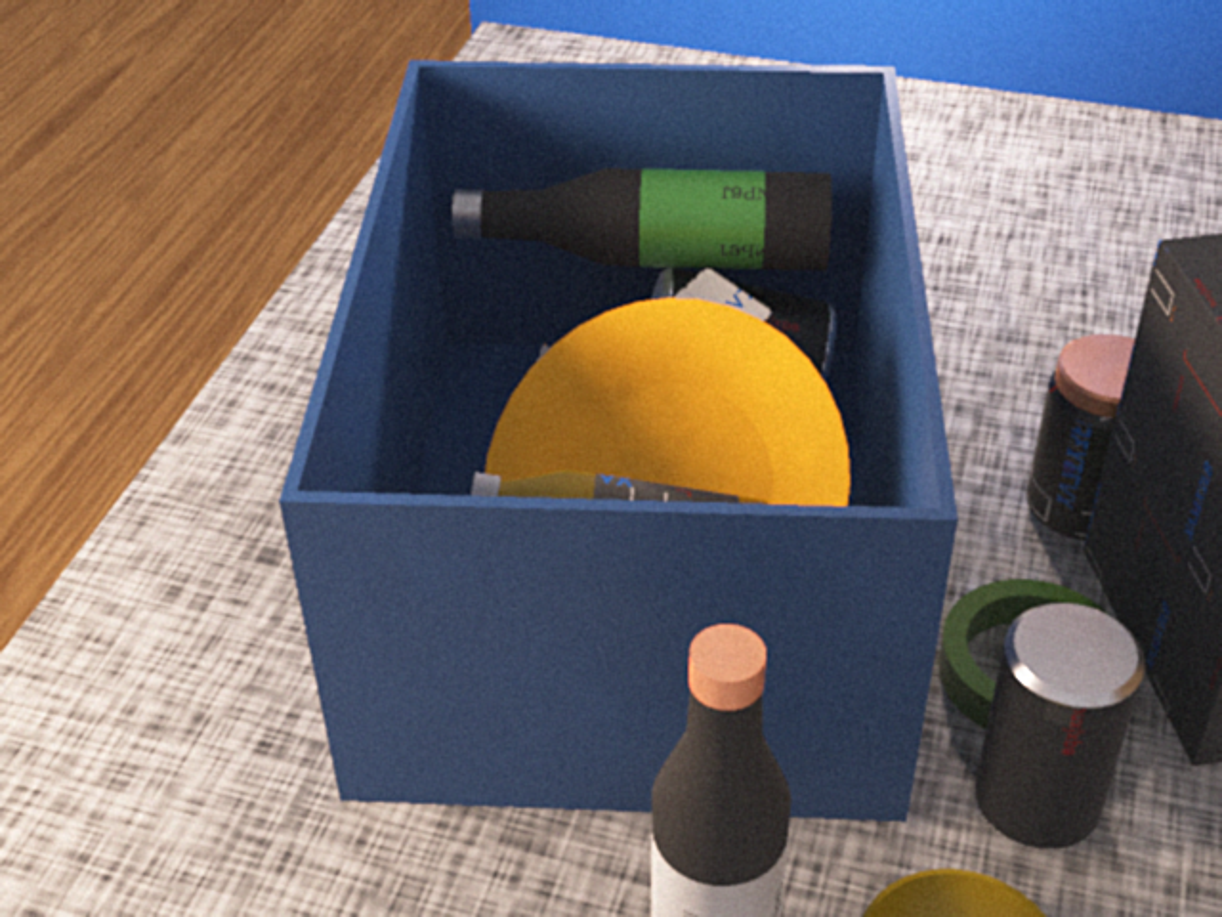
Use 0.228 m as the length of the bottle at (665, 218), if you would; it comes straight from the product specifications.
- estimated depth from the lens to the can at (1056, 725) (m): 0.786
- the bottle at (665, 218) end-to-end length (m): 0.228
